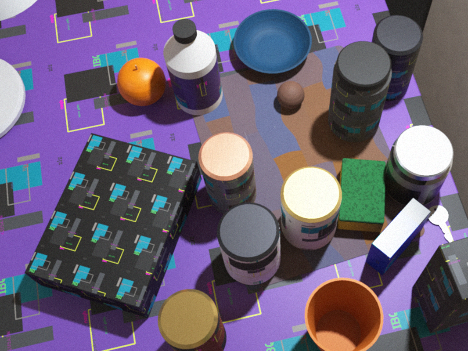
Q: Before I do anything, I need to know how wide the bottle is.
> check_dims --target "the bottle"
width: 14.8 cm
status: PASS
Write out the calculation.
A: True size ≈ 14.8 cm (from the question)
Answer: 14.8 cm
